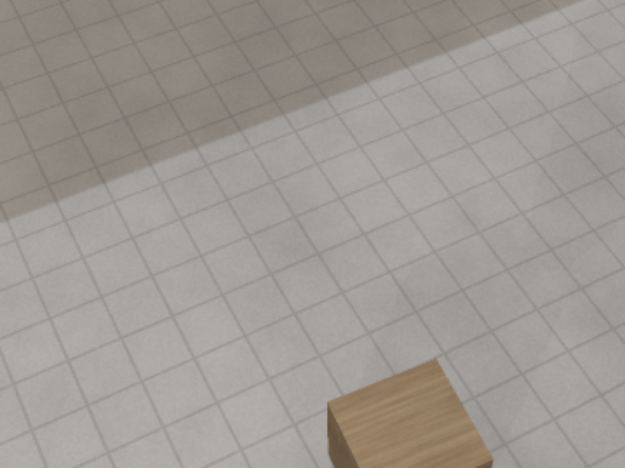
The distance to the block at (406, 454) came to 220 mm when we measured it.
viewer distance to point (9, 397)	259 mm
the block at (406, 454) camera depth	220 mm
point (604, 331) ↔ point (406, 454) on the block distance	74 mm
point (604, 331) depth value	266 mm
